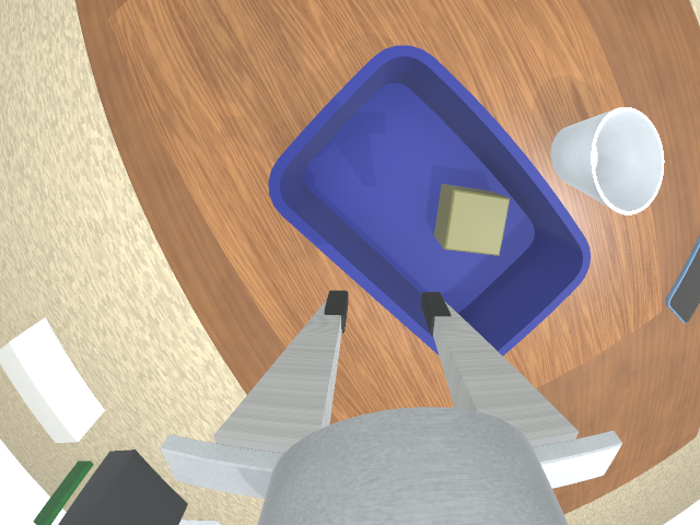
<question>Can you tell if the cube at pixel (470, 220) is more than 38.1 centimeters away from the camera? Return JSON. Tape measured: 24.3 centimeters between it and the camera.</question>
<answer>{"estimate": false}</answer>
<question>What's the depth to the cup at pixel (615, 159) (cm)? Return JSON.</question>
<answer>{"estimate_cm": 23.6}</answer>
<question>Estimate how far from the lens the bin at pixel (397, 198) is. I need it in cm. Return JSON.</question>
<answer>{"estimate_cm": 28.6}</answer>
